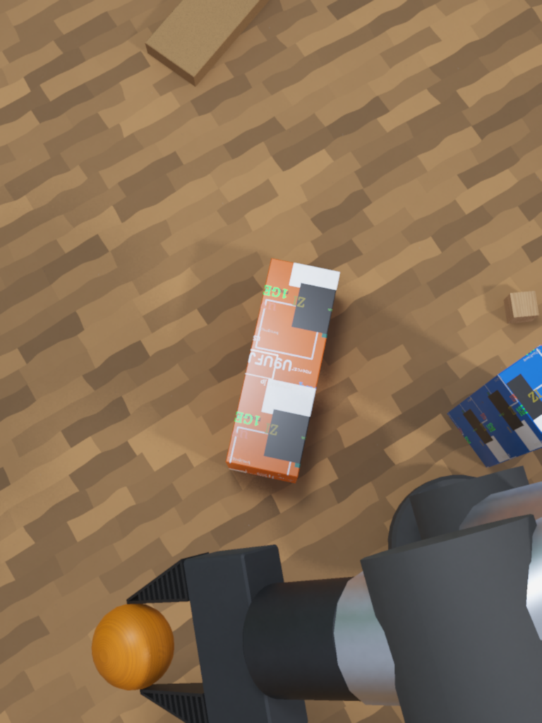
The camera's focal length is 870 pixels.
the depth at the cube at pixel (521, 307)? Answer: approx. 90.9 centimetres
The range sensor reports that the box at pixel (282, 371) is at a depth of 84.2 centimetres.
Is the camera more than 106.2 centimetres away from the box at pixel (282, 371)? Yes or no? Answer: no
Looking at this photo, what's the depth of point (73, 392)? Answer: approx. 91.8 centimetres
